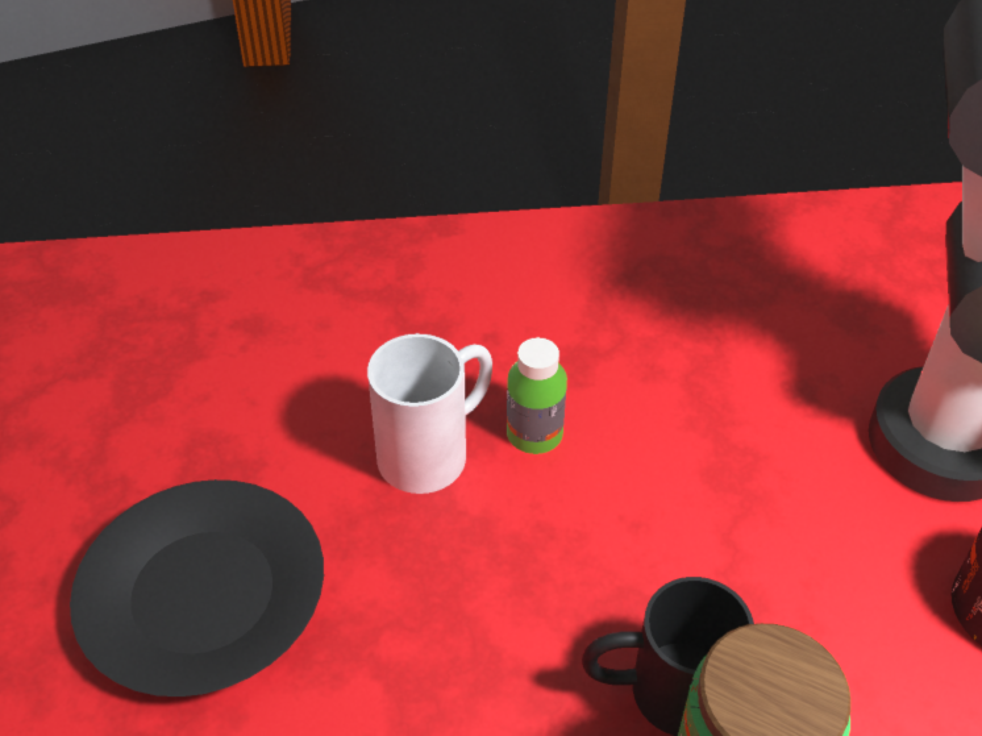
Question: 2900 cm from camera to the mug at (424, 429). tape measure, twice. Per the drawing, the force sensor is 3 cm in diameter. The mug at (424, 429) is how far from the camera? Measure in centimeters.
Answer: About 85.4 cm, going by the photo. Is 2900 cm a typo?

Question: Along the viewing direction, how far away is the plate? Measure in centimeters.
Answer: about 84.2 cm

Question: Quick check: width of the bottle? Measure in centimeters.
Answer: about 4.3 cm

